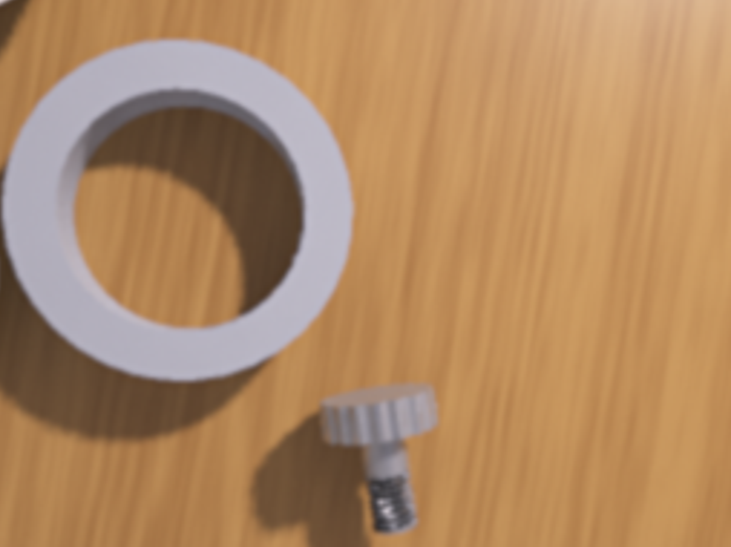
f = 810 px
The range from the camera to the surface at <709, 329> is 30 cm.
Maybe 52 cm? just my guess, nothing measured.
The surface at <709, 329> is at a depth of 30 cm.
